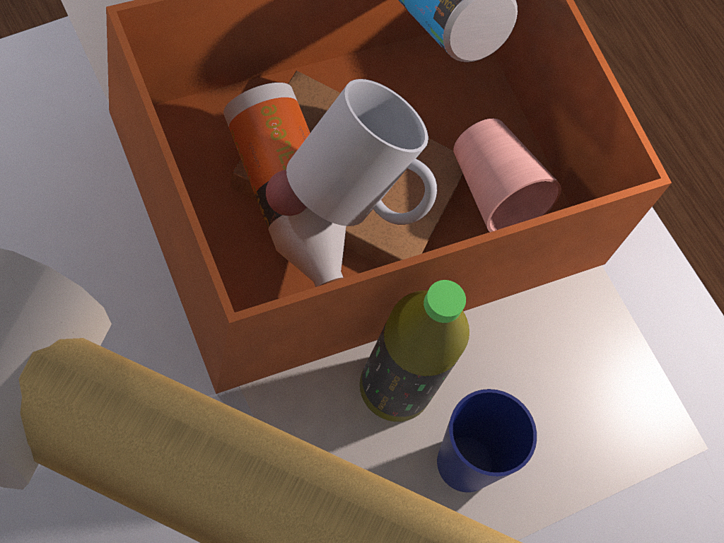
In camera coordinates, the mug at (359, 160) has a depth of 103 cm.
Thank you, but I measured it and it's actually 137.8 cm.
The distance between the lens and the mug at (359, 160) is 137.8 cm.
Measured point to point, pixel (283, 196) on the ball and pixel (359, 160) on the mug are 11.6 cm apart.
